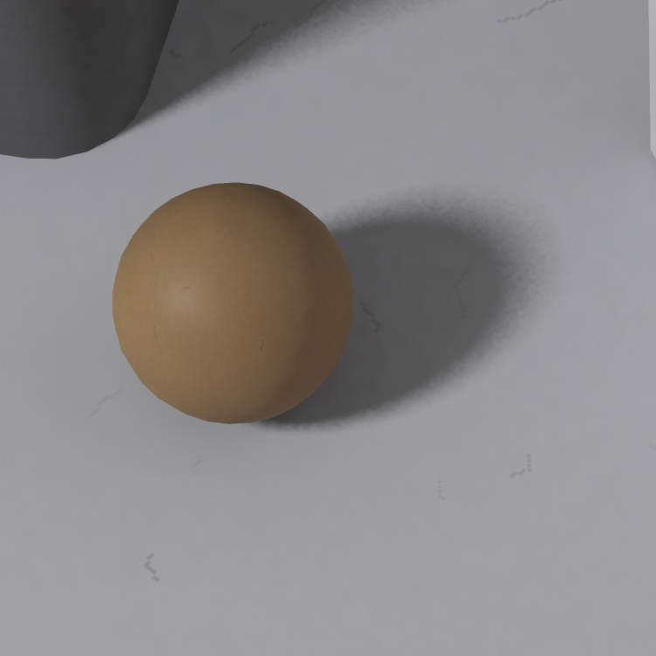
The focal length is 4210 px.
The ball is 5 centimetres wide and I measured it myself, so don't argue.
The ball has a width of 5 centimetres.
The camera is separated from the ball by 86 centimetres.
